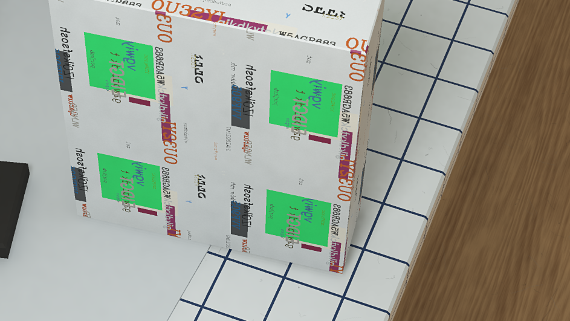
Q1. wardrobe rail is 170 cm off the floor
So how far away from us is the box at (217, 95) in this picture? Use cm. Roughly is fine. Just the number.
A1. 80

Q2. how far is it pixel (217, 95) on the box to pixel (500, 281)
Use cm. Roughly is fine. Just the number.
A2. 102

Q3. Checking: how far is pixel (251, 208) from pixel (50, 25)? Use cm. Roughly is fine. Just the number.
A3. 24

